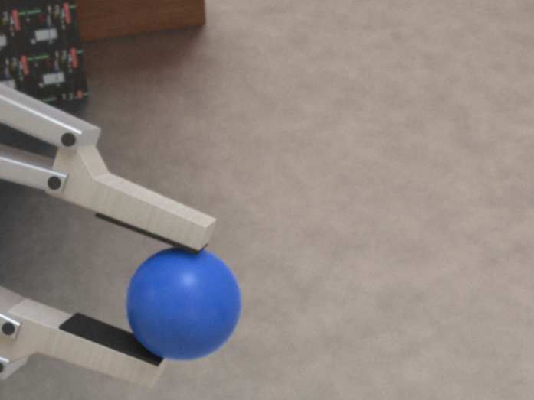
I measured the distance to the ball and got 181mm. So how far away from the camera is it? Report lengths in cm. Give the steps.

Depth ≈ 18.1 cm (your figure)
No estimate is needed, so the answer is 18.1 cm.
